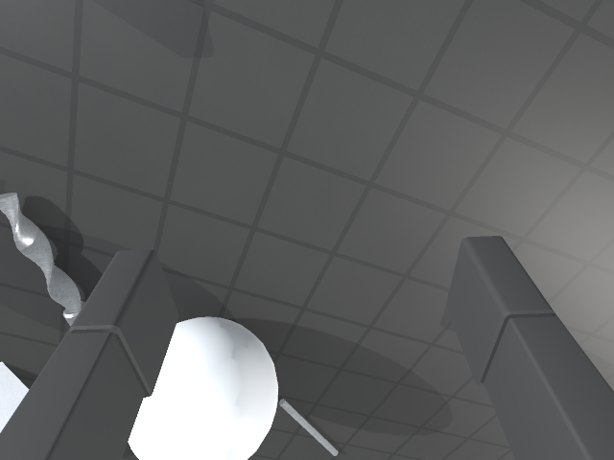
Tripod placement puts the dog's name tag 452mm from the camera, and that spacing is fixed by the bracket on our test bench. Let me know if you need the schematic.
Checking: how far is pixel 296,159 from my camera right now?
Close to 145mm.
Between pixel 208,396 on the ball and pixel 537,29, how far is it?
Straight line: 167mm.
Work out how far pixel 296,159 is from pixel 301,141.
Roughly 7mm.
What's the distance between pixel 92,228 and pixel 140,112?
Estimated: 59mm.
